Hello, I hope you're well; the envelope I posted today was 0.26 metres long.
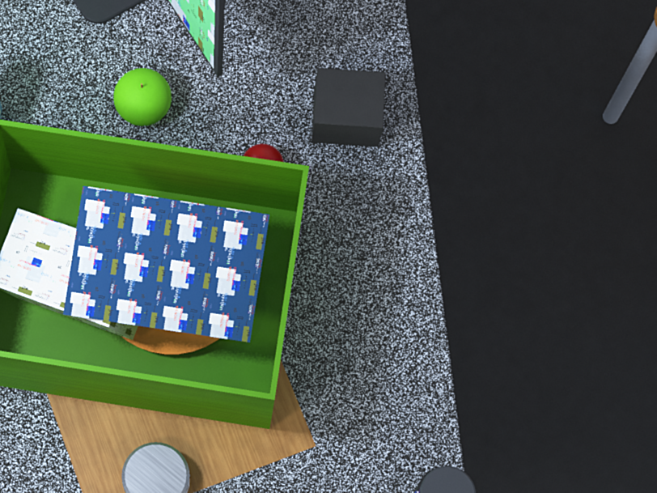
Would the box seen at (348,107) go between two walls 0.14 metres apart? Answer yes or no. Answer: yes
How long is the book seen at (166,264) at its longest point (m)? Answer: roughly 0.23 metres
